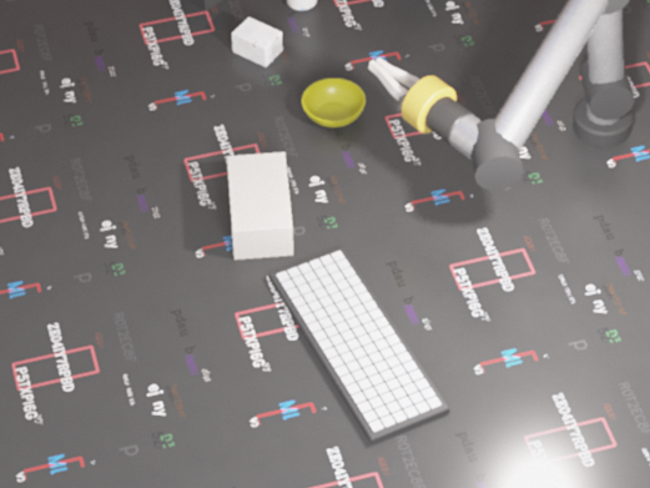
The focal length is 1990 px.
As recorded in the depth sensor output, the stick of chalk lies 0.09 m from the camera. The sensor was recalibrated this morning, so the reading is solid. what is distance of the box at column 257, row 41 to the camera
3.4 m
